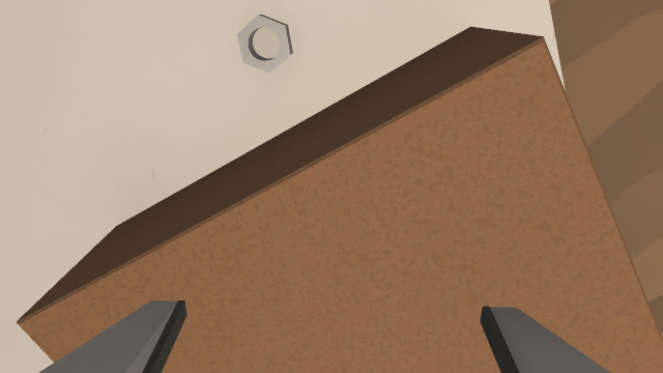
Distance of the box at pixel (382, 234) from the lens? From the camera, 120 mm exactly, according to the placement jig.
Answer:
120 mm
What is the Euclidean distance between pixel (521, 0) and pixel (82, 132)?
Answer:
166 mm
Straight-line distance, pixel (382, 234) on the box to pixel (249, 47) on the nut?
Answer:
83 mm
